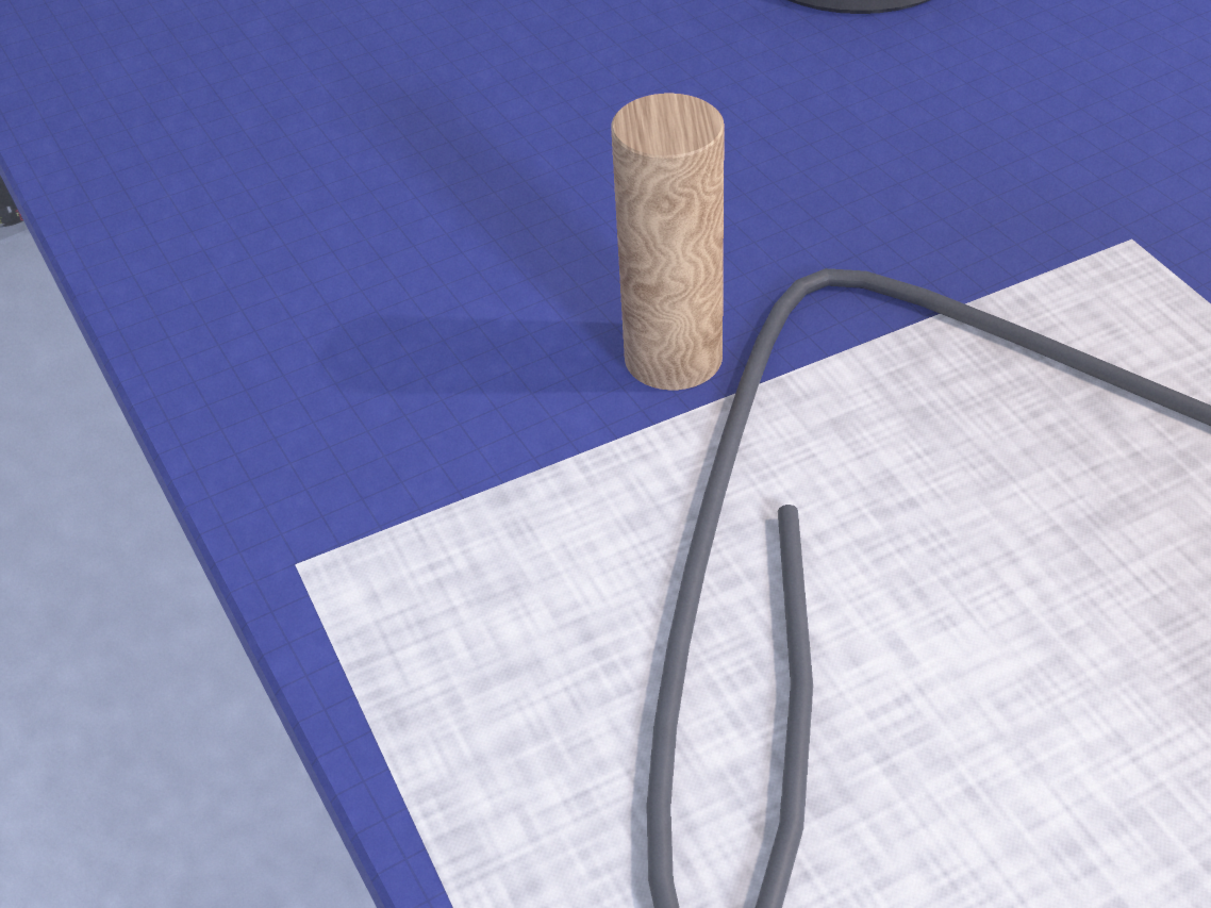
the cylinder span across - 3 centimeters
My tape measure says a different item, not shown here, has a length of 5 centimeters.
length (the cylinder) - 9 centimeters
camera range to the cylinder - 43 centimeters
